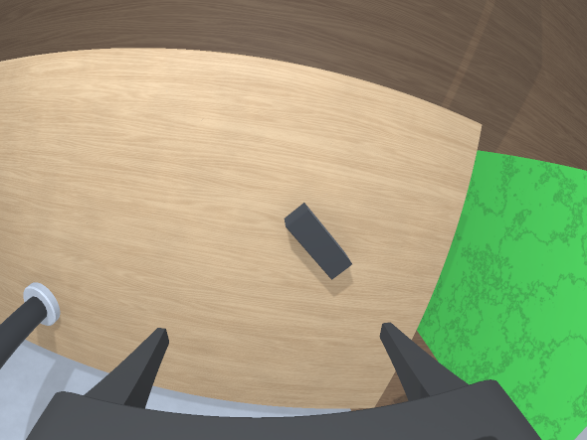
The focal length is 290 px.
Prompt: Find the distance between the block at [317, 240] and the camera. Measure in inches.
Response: 14.3 inches

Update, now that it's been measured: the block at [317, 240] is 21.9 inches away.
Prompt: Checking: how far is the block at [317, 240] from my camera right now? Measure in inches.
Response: 21.9 inches

